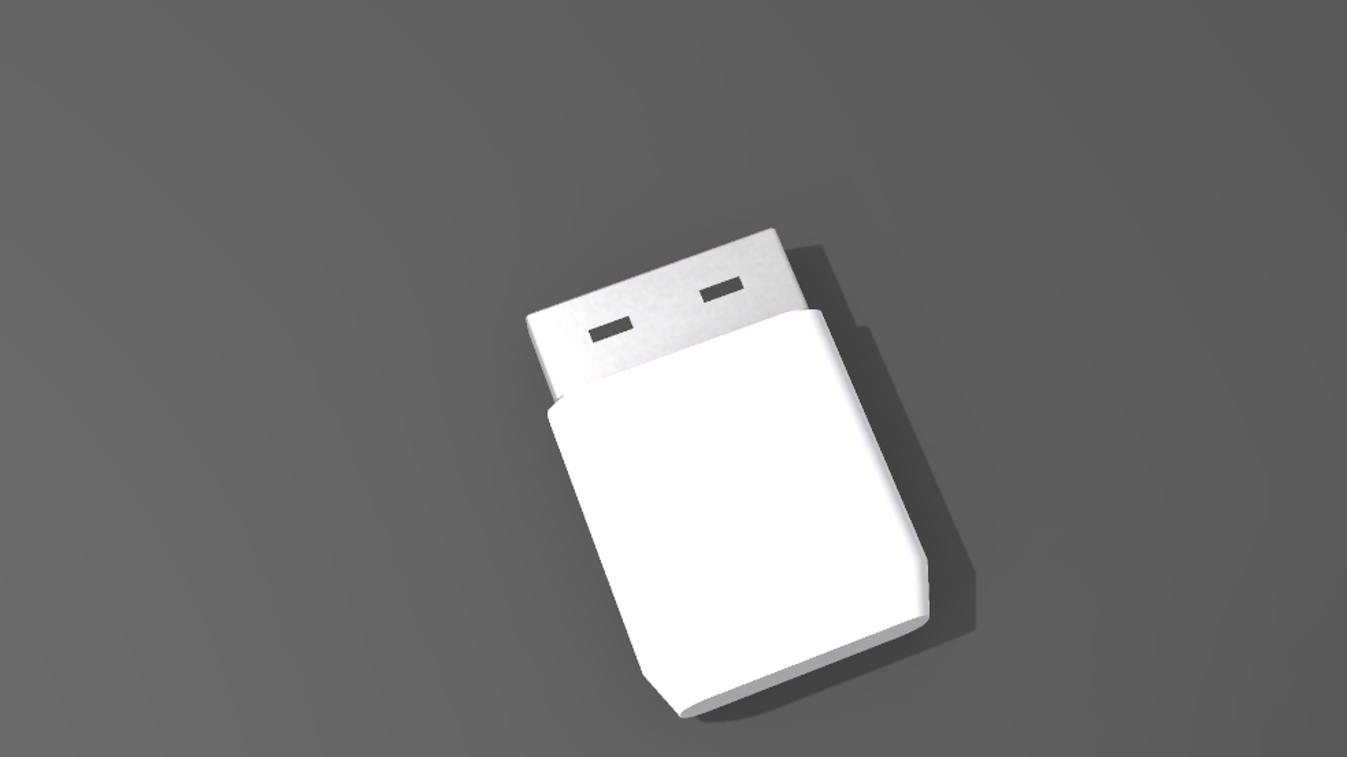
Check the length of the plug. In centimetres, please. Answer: ~5.1 cm
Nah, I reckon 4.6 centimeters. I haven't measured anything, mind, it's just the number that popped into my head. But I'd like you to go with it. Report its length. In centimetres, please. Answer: ~5.1 cm
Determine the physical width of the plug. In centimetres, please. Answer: ~3.5 cm
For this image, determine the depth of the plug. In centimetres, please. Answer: ~24.4 cm
